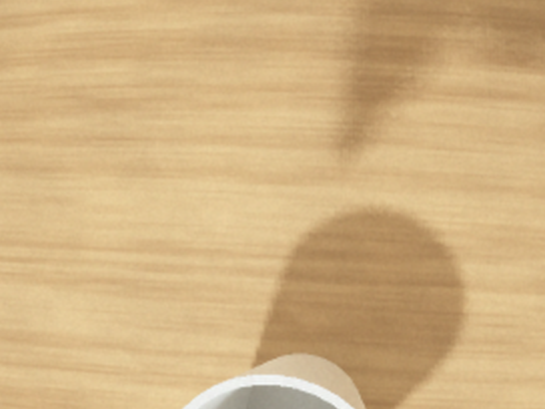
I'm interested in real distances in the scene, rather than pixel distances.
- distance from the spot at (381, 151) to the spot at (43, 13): 167 mm
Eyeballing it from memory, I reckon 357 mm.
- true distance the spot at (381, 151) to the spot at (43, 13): 167 mm
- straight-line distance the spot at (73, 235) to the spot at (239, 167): 81 mm
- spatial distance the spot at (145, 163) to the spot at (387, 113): 104 mm
